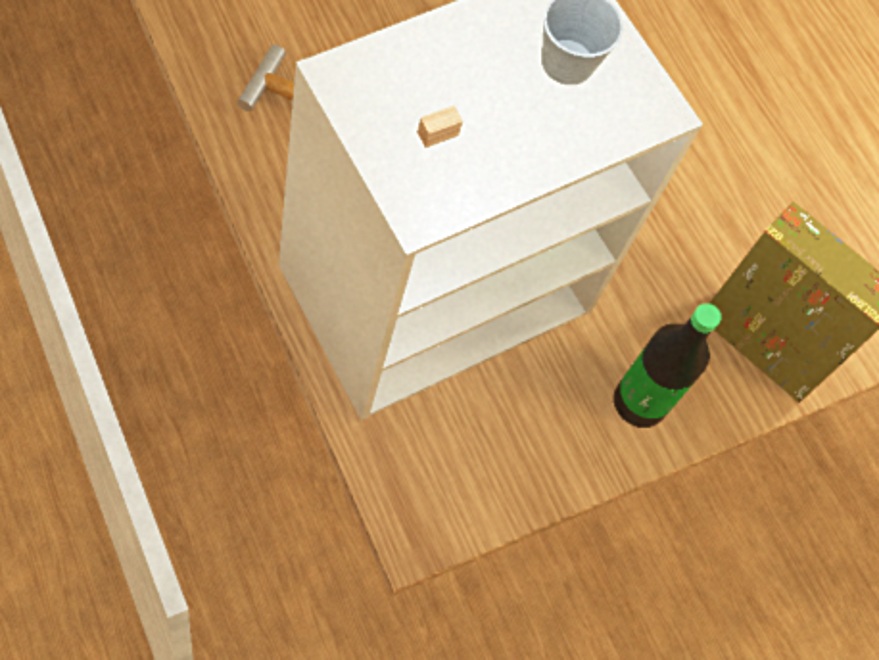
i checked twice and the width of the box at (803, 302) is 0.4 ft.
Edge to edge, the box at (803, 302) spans 0.4 ft.
